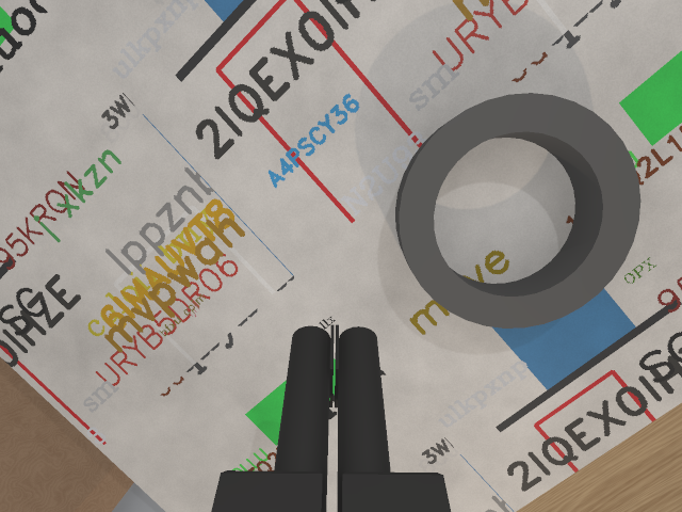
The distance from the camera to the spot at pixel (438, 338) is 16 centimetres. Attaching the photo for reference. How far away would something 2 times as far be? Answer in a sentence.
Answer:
That comes to 32 centimetres.
